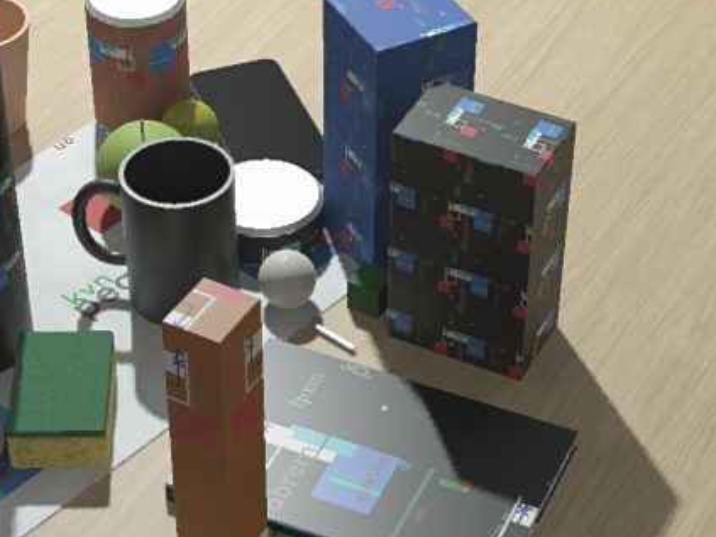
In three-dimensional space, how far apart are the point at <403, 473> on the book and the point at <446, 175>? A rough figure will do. About 0.2 m apart.
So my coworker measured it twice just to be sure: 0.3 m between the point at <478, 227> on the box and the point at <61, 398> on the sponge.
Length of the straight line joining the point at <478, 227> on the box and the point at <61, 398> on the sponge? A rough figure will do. I get 0.3 m.
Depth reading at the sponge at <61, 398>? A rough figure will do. That's 1.4 m.
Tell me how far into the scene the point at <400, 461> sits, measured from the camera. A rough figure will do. 1.4 m.
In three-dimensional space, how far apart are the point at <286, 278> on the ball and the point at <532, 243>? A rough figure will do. I get 0.2 m.
